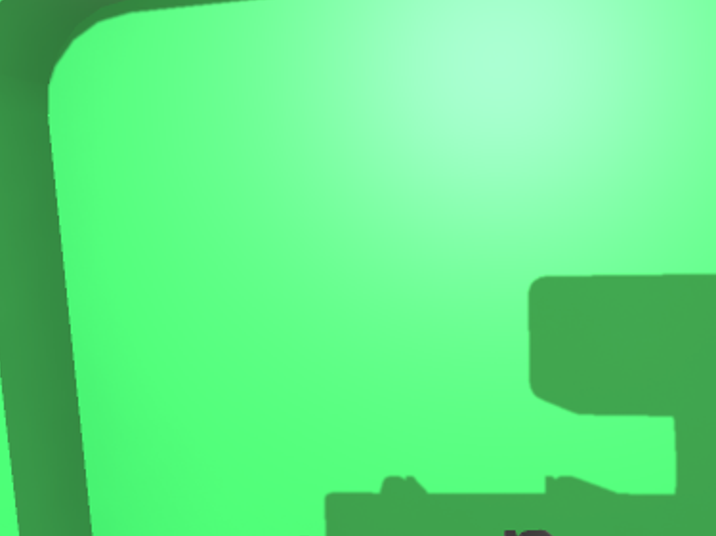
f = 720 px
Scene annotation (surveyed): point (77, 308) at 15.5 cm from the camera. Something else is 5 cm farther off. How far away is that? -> 20.5 cm
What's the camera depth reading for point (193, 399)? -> Roughly 15 cm
